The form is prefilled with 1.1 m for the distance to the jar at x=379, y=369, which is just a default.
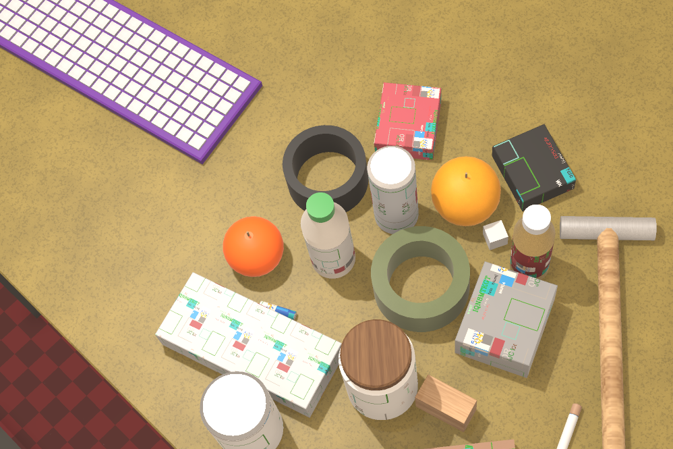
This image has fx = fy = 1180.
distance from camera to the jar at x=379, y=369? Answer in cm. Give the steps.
Physical span ≈ 7.8 cm
Edges: (344, 380), (414, 358)
Span in pixels = √((414 − 344)² + (380 − 358)²) = 73 px
Depth = focal length × physical span / span in pixels = 1180 × 7.8 / 73 = 126.1 cm
